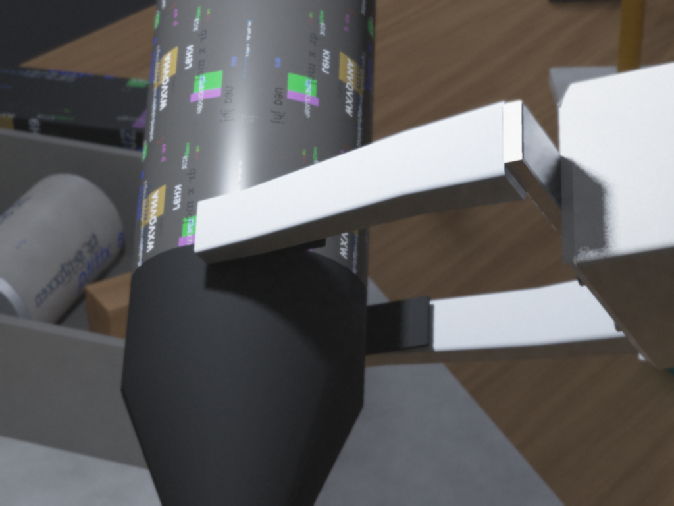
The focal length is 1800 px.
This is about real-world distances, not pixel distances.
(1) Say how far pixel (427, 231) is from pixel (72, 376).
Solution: about 31.2 cm
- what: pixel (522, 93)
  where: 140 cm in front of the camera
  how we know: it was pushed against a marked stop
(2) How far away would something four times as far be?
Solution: 560 cm
